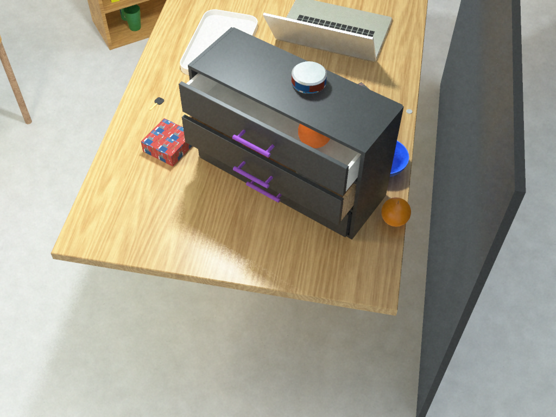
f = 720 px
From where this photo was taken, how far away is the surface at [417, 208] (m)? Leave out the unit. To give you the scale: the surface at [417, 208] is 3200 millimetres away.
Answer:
3.2
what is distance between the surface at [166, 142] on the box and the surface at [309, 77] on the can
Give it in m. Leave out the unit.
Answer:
0.6
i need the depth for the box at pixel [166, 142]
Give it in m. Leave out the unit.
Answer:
2.34
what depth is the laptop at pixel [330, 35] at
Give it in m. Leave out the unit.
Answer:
2.5
